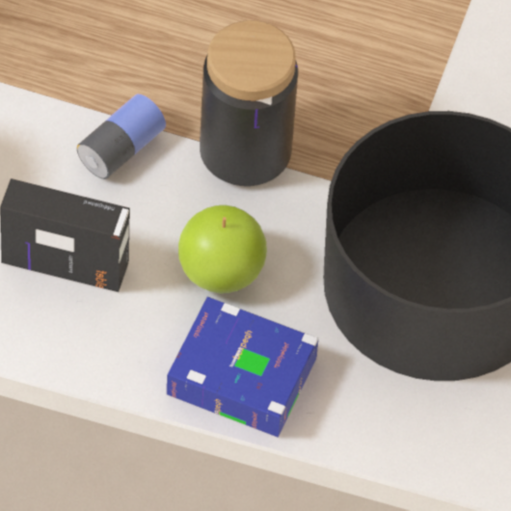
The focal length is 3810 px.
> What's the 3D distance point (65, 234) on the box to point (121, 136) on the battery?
11 cm.
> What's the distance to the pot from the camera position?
276 cm.
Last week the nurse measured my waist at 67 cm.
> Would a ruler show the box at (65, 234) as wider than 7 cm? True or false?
True.
